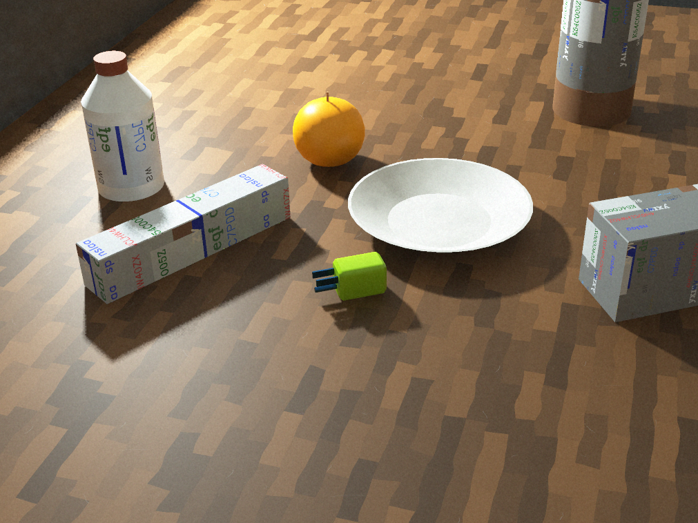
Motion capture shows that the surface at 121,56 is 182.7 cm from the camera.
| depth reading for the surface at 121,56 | 182.7 cm |
